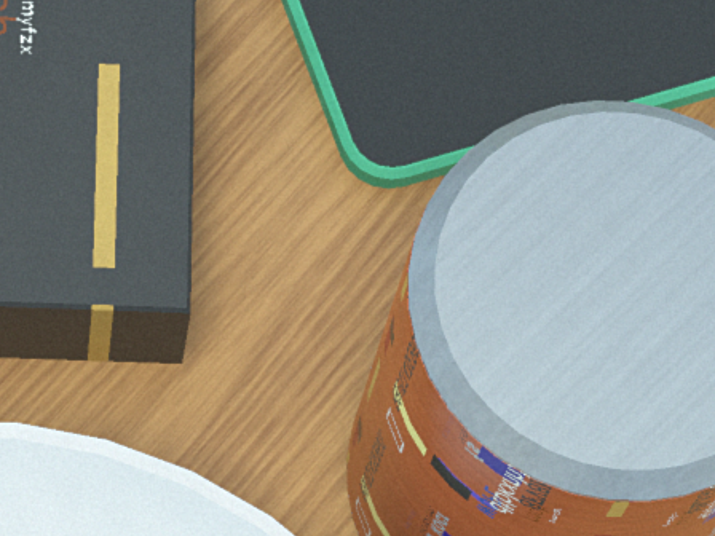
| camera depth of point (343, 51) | 68 cm. |
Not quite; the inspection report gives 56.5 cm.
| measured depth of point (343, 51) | 56.5 cm. |
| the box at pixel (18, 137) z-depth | 53.2 cm. |
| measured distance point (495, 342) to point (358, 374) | 9.6 cm. |
